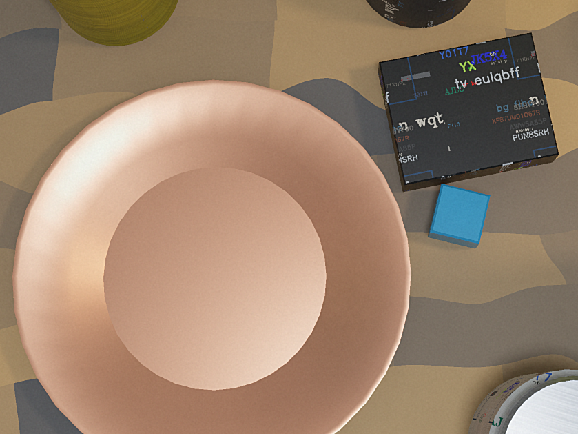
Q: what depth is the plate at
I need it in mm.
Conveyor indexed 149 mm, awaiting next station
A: 762 mm.
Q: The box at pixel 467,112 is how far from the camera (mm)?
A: 753 mm.
